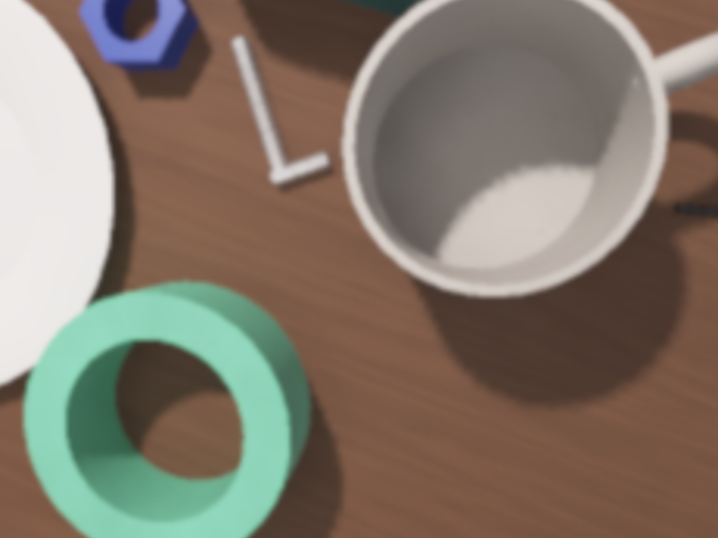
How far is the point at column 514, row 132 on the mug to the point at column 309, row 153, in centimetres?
8.2 cm.
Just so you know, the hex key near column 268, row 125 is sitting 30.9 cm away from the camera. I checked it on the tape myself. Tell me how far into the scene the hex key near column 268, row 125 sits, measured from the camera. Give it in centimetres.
30.9 cm.
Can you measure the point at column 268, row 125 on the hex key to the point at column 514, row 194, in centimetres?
10.5 cm.
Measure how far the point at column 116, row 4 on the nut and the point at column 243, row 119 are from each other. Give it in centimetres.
7.1 cm.
